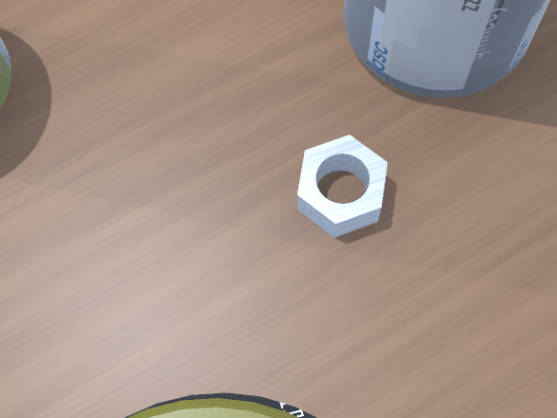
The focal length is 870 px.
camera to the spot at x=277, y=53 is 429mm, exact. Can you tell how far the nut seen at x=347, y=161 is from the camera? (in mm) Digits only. 396
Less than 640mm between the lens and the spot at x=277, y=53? yes
